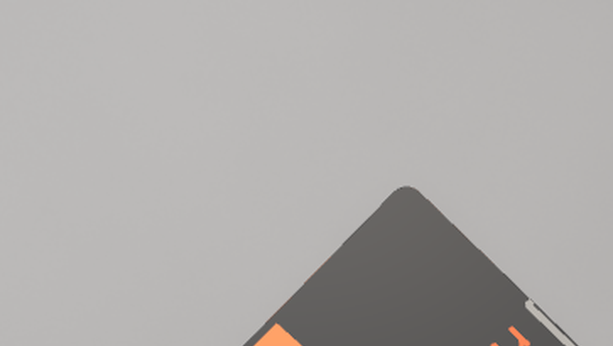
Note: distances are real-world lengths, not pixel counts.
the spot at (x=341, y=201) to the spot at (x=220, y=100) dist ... 2.8 cm.
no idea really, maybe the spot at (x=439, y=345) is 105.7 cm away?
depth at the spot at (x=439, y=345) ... 15.5 cm.
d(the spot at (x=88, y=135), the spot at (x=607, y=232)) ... 9.4 cm.
